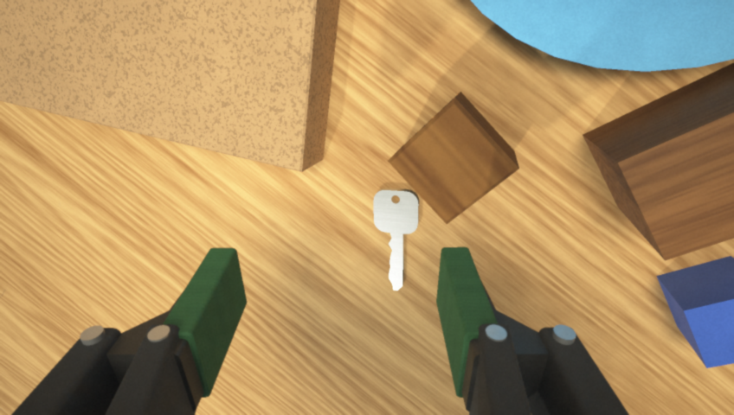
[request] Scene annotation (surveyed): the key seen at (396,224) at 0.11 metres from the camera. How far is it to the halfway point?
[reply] That comes to 0.055 metres.
